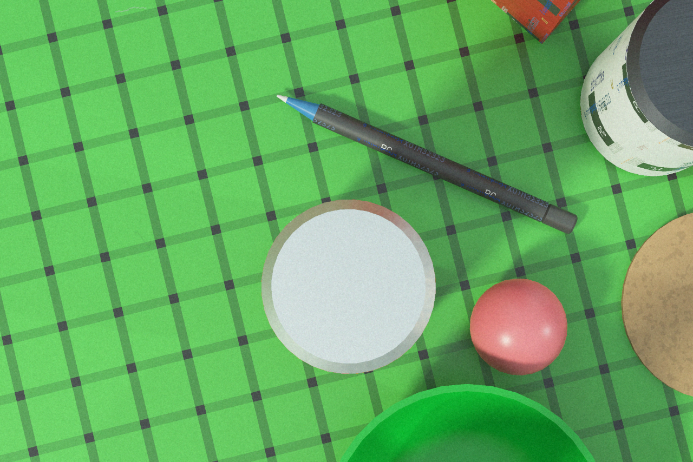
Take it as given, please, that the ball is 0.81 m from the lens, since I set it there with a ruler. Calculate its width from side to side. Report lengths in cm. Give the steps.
Depth ~ 81.0 cm, as given
Edges: (470, 327), (567, 327)
Size in pixels = 567 - 470 = 97 px
Focal length ~ 1480 px
Actual size = depth * size in pixels / focal length = 81.0 * 97 / 1480 = 5.3 cm
